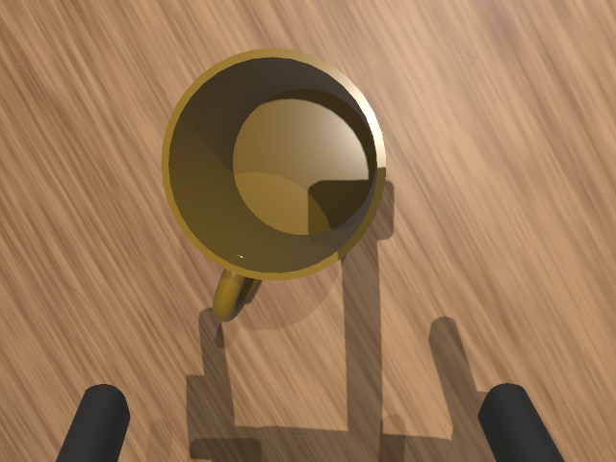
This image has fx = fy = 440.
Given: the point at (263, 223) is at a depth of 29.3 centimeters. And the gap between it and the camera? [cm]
29.3 centimeters
